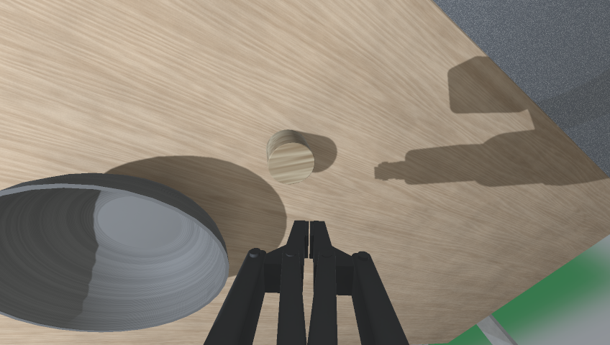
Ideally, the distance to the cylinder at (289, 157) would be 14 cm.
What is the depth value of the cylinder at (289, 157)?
The depth is 17.5 cm.
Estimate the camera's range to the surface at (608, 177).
35.5 cm from the camera.
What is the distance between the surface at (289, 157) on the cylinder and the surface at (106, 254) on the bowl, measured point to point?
Looks like 21.7 cm.
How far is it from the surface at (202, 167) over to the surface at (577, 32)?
~213.5 cm
